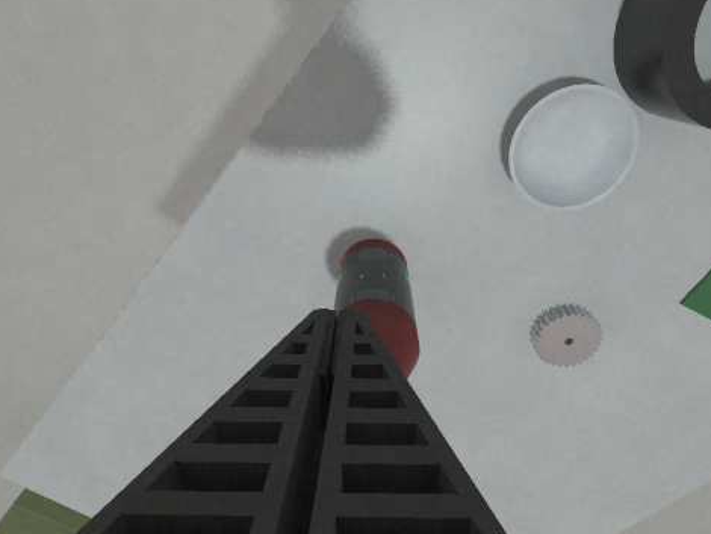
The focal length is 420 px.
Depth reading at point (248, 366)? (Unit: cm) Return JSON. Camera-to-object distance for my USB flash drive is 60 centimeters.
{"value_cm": 37}
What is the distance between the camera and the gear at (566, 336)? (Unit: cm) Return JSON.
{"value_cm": 32.6}
